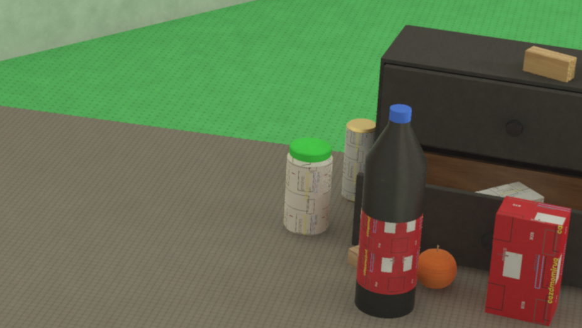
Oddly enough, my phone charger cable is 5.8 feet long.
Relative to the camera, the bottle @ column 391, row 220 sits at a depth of 7 feet.
